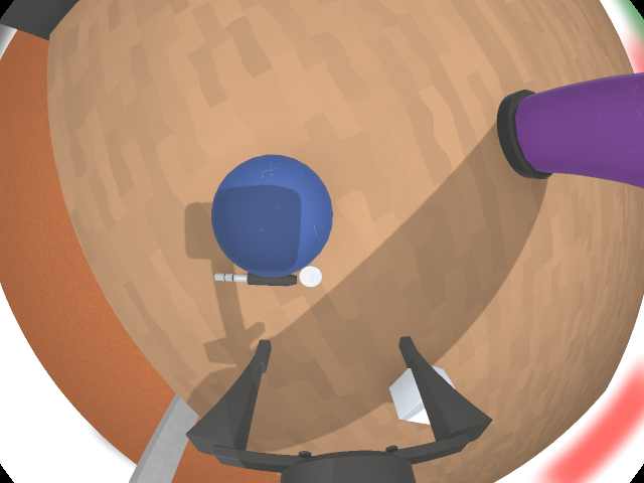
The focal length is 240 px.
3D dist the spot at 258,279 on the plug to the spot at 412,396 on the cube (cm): 18.5
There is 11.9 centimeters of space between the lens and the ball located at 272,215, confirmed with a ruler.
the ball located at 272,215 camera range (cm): 11.9
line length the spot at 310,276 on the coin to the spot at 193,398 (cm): 25.4
